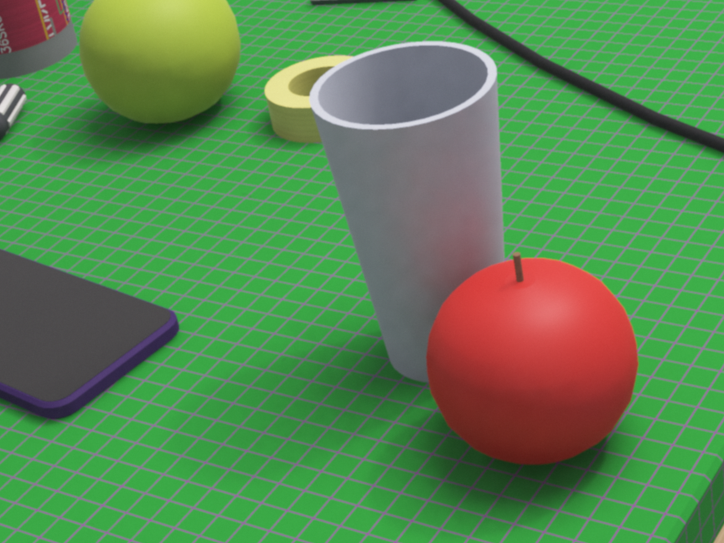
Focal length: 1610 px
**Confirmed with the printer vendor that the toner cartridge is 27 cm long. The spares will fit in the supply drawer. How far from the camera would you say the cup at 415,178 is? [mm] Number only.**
540

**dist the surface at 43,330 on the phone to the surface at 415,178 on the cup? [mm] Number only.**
197

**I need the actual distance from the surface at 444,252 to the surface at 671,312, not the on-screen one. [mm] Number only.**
103

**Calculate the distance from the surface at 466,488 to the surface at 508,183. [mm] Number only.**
203

